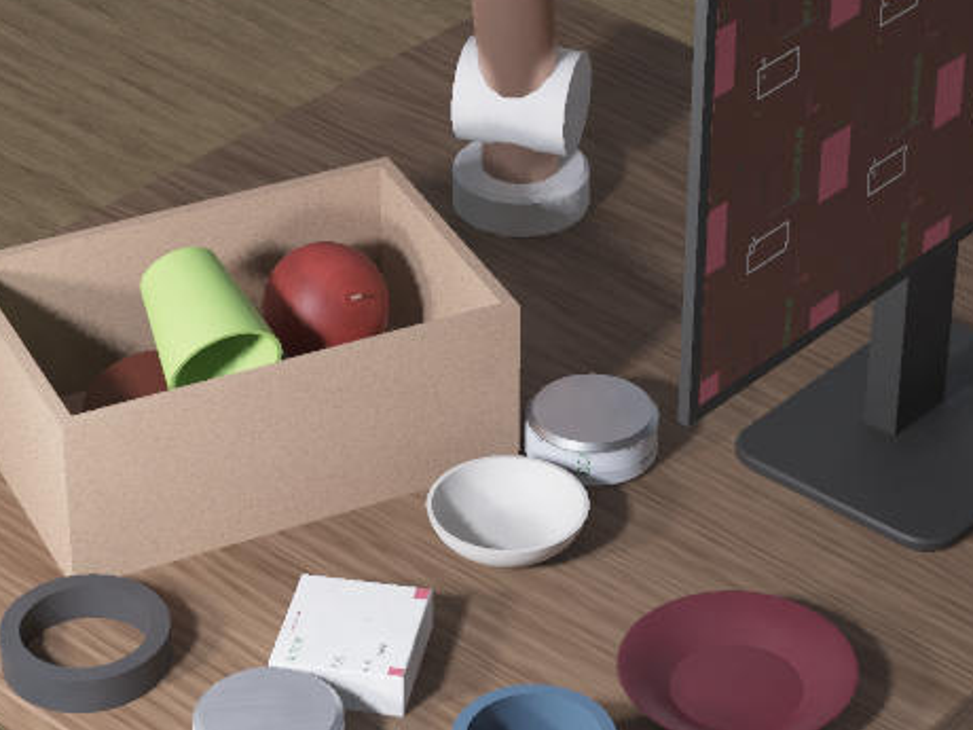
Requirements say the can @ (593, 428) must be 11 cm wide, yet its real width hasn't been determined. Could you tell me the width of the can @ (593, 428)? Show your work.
Depth ≈ 216.4 cm
Endpoints: (525, 431), (656, 431)
Size in pixels = 656 − 525 = 131 px
Focal length ≈ 3410 px
Physical size = depth × size in pixels / focal length = 216.4 × 131 / 3410 = 8.3 cm
